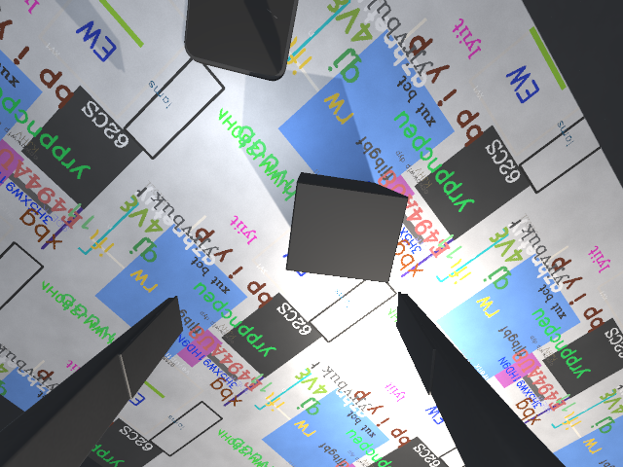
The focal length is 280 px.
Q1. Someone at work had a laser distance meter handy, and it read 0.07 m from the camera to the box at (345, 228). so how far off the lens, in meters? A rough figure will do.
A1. 0.07

